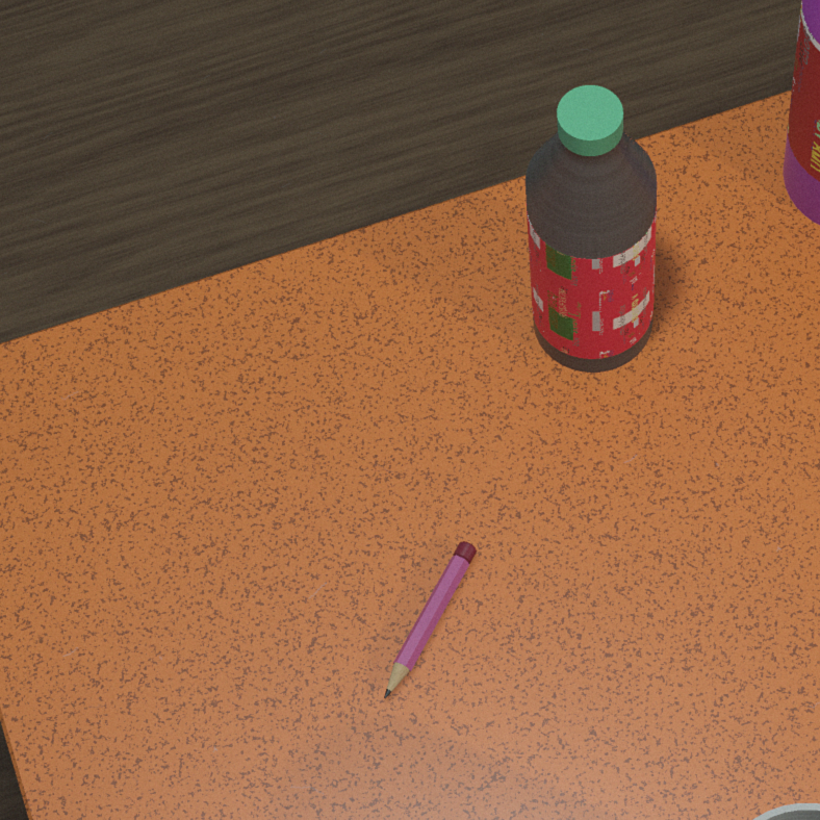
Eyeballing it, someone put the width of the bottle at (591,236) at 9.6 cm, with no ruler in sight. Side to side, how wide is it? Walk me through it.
Distance from the camera: about 118.7 cm
Edges: (528, 228), (655, 228)
Span in the image = 655 - 528 = 127 px
Focal length: about 2500 px
Actual span = distance from the camera * span in the image / focal length = 118.7 * 127 / 2500 = 6.0 cm
